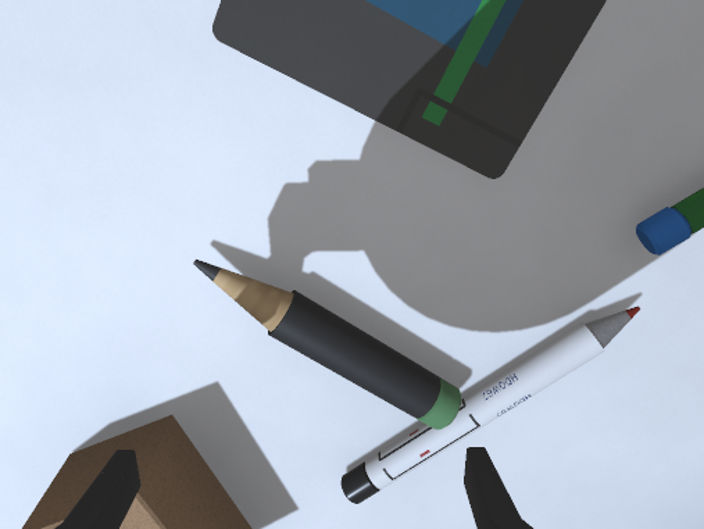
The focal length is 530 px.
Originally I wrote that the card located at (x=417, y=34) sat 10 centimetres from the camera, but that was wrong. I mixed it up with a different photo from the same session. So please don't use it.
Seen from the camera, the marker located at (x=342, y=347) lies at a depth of 15.3 centimetres.
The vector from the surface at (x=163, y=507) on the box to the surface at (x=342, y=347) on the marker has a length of 7 centimetres.
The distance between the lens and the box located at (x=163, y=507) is 15.3 centimetres.
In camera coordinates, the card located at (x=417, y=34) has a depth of 13.5 centimetres.
